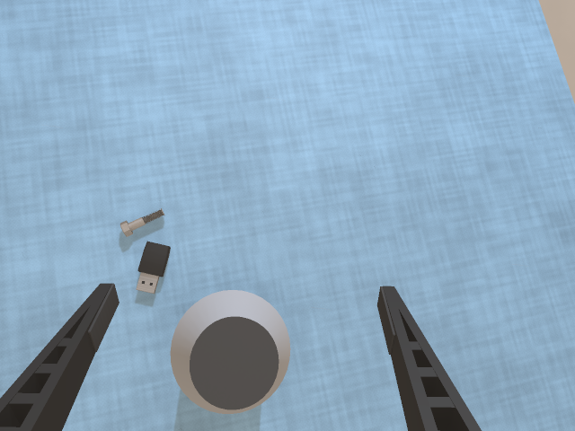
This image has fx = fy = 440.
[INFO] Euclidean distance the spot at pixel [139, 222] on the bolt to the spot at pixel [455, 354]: 24 cm
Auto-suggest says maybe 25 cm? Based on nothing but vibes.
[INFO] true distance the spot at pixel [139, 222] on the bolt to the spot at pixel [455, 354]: 24 cm
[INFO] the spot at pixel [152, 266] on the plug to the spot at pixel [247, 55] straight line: 18 cm
